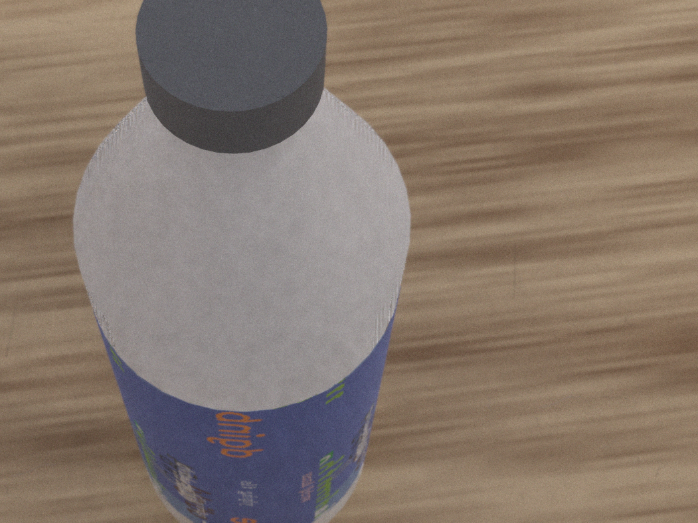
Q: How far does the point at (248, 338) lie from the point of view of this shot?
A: approximately 24.4 centimeters
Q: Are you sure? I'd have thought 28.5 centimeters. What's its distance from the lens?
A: approximately 24.4 centimeters
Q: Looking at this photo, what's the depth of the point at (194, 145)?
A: approximately 21.1 centimeters
